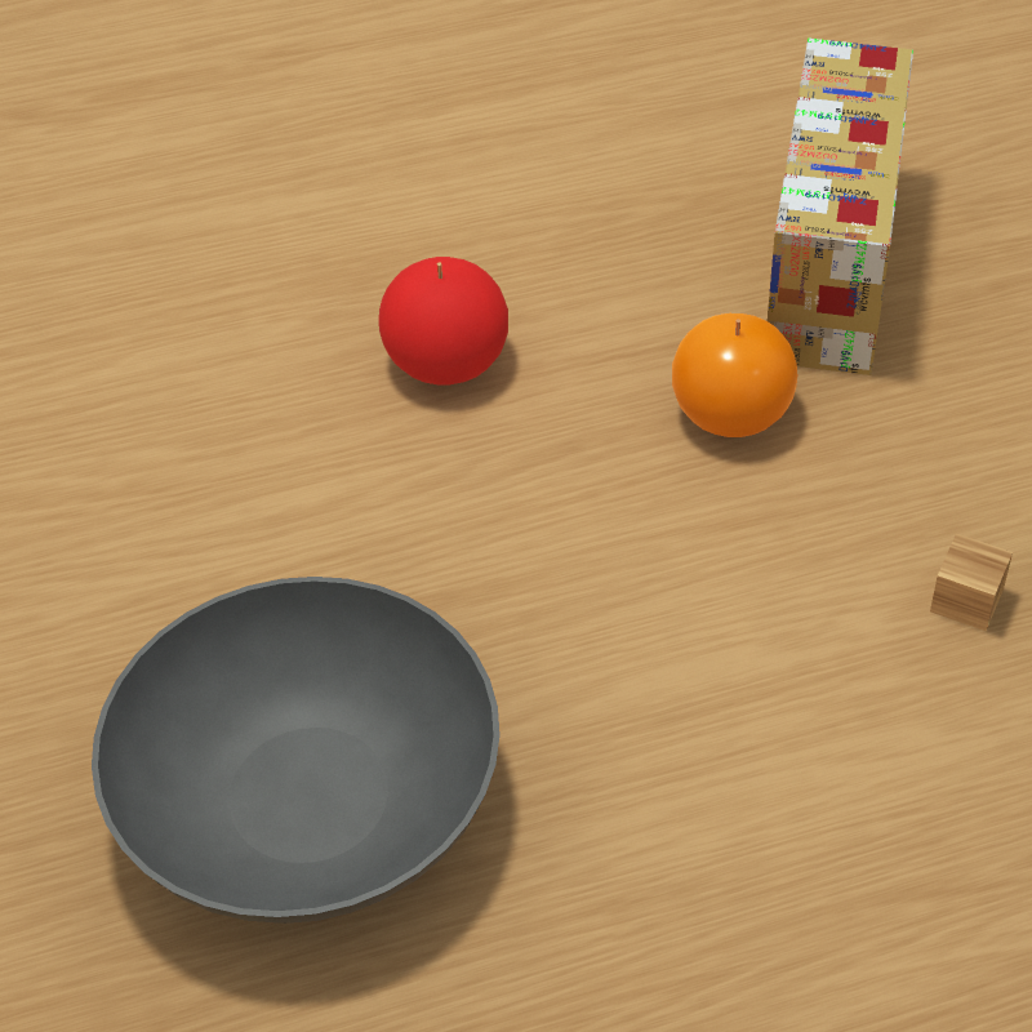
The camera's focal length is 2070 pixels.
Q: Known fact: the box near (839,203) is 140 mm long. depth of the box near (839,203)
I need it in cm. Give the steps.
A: Actual size ≈ 14.0 cm (as stated)
Edge pixels: (816, 368), (856, 44)
Size in the image = √((856 - 816)² + (368 - 44)²) = 326 px
Depth = focal length × actual size / size in the image = 2070 × 14.0 / 326 = 88.9 cm
